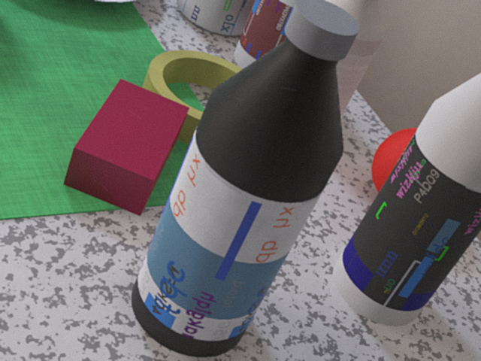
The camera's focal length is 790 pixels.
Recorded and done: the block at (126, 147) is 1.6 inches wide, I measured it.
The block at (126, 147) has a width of 1.6 inches.
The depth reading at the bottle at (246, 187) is 10.7 inches.
